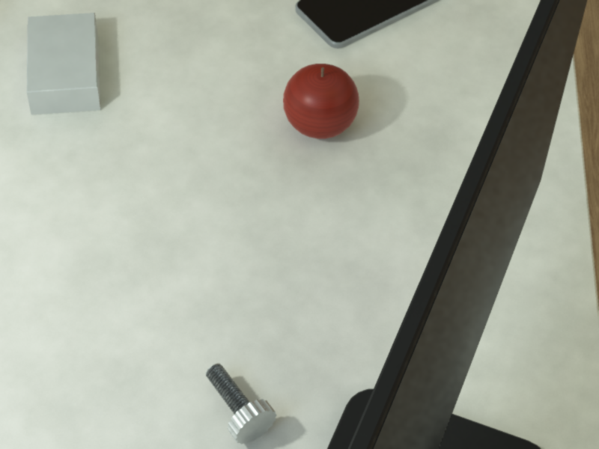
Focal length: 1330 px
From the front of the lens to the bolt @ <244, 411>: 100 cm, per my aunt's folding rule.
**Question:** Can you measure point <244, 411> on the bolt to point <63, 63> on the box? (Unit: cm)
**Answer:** 41.1 cm

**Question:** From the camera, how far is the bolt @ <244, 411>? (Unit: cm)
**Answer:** 100 cm

